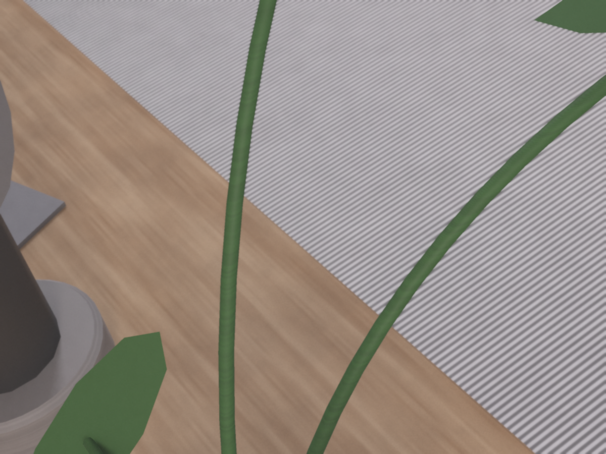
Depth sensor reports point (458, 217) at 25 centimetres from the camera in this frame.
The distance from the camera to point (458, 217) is 25 centimetres.
